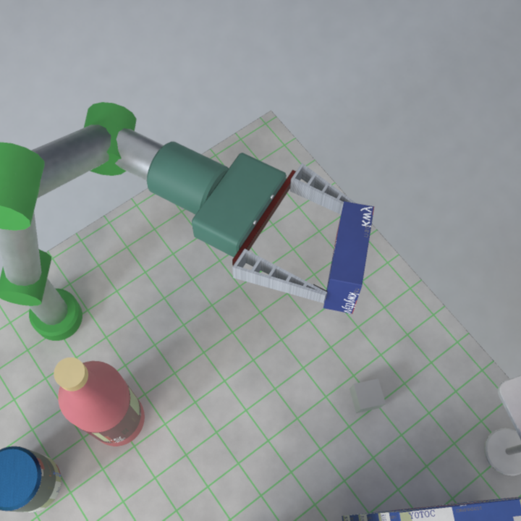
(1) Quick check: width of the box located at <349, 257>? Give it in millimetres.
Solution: 29
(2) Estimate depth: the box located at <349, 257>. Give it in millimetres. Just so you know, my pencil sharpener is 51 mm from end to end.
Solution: 606
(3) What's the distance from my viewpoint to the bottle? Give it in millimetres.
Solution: 712
